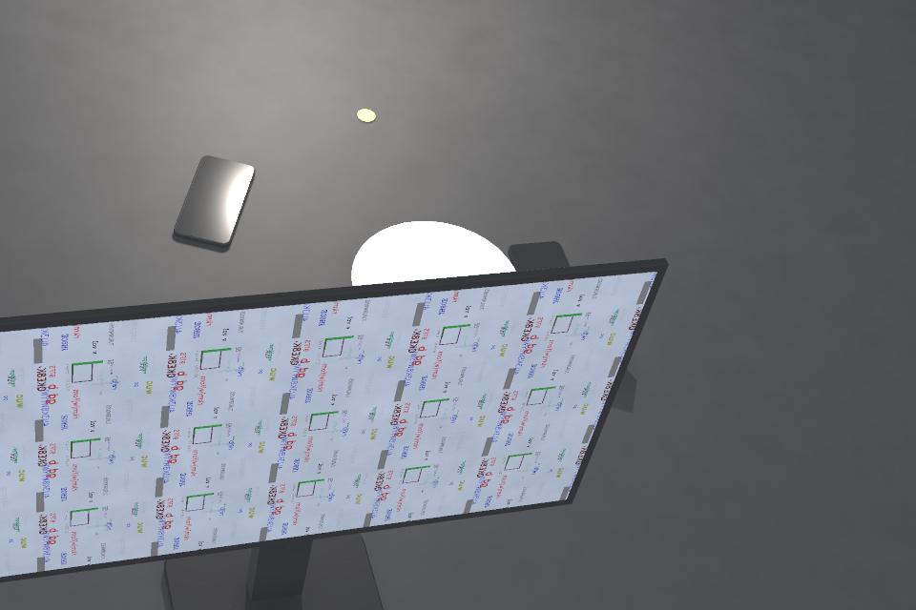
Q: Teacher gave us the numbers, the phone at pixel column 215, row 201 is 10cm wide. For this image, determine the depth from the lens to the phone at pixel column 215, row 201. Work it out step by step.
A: Physical span = 10.0 cm (from the question)
Opposite edges: (188, 192), (241, 211)
Span in the image = √((241 − 188)² + (211 − 192)²) = 56 px
Focal length ≈ 1650 px
Distance = focal length × physical span / span in the image = 1650 × 10.0 / 56 = 294.6 cm
